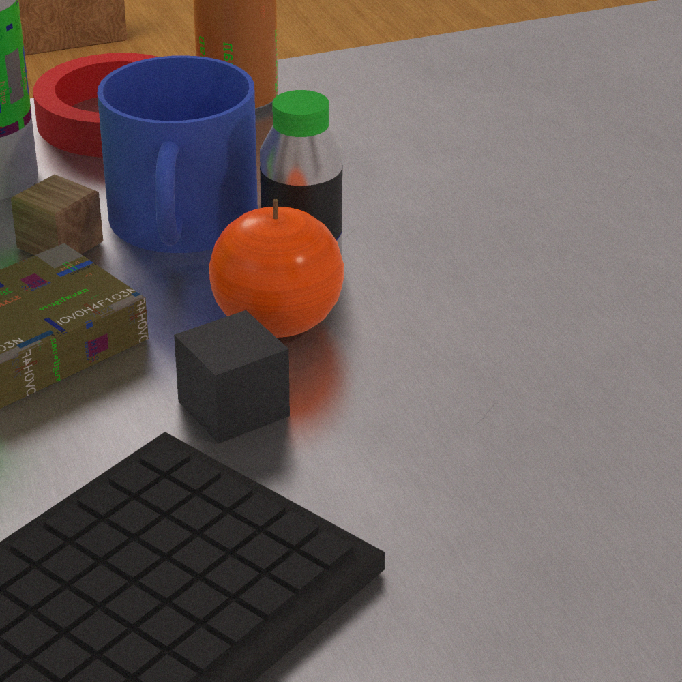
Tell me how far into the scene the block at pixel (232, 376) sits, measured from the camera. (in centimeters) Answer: 73.4 cm.
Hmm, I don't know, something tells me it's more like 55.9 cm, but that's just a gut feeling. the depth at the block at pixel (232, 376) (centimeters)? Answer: 73.4 cm.
